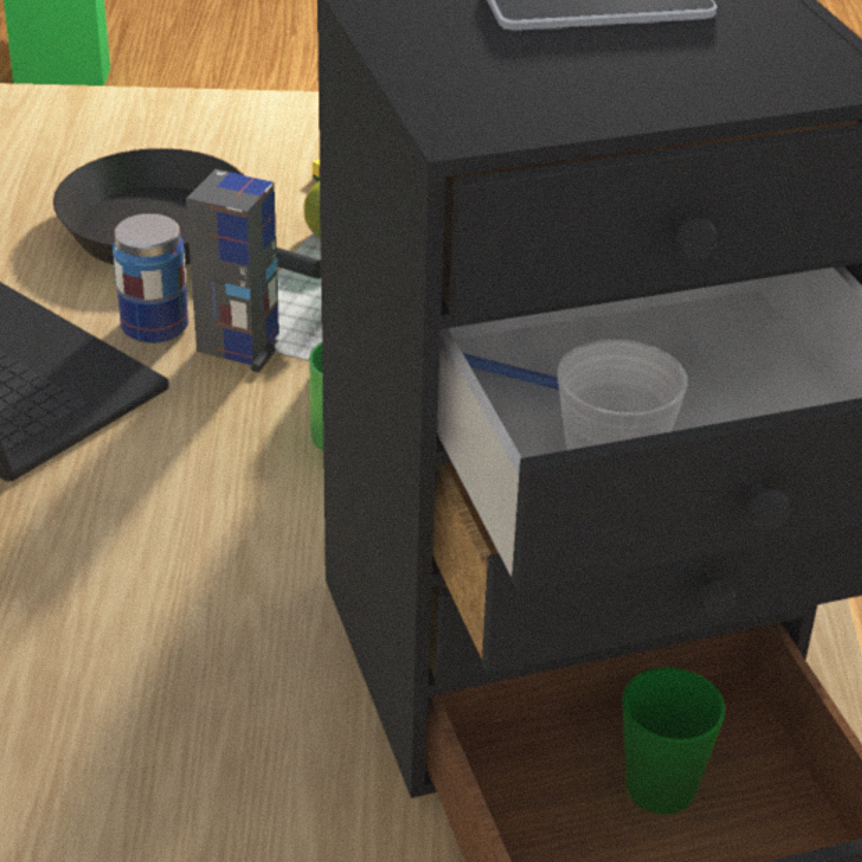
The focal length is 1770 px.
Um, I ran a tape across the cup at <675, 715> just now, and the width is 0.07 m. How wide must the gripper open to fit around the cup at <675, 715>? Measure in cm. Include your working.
True span = 7.0 cm (as stated)
Answer: 7.0 cm
